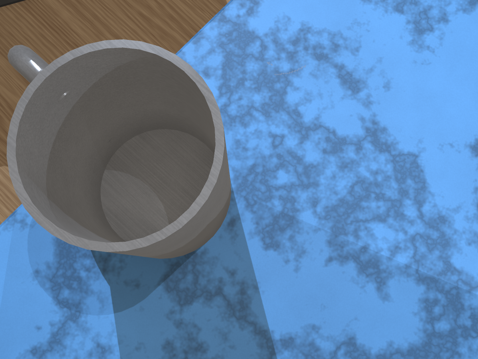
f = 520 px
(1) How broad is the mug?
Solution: roughly 7.3cm
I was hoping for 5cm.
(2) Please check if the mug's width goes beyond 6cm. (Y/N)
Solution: Y
